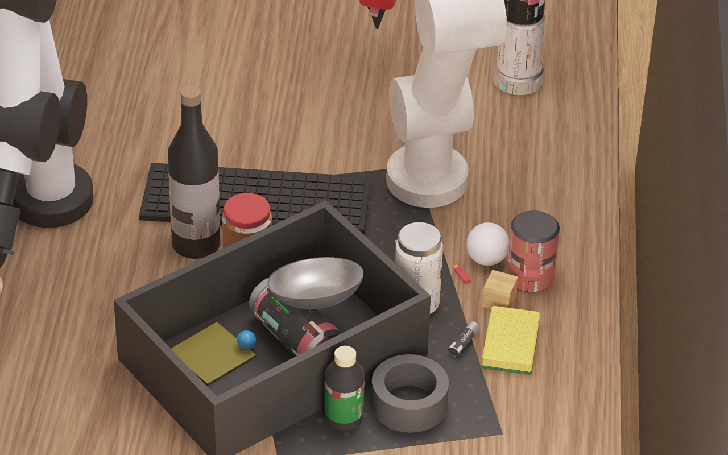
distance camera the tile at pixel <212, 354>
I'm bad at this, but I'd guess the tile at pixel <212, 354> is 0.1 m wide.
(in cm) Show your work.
True size ≈ 8.7 cm
Edges: (189, 367), (237, 338)
Size in pixels = sqrt((237 - 189)^2 + (367 - 338)^2) = 56 px
Focal length ≈ 2280 px
Distance from the camera = focal length * true size / size in pixels = 2280 * 8.7 / 56 = 354.2 cm
